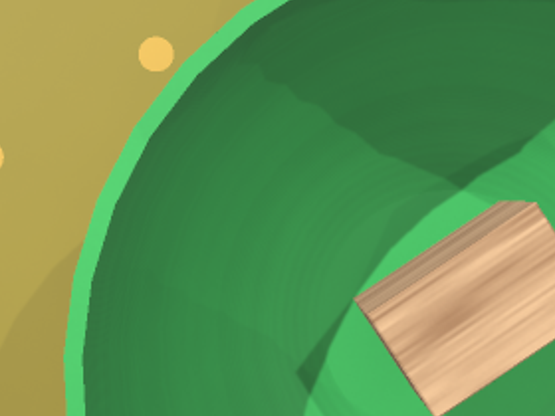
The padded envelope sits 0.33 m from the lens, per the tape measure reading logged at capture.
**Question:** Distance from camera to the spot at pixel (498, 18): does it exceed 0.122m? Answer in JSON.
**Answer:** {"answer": true}

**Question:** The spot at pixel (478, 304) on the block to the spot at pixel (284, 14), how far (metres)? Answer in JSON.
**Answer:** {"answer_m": 0.07}

